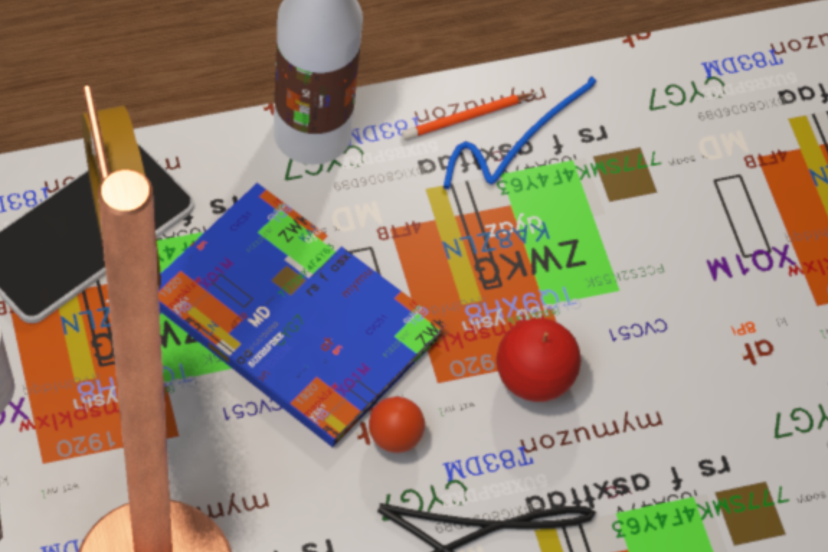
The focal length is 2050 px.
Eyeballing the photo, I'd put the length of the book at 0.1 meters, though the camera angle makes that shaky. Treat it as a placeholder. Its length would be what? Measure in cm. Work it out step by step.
Distance from the camera ≈ 148.4 cm
Endpoints: (199, 236), (390, 387)
Apparent size = √((390 − 199)² + (387 − 236)²) = 243 px
Real size = distance from the camera × apparent size / focal length = 148.4 × 243 / 2050 = 17.6 cm
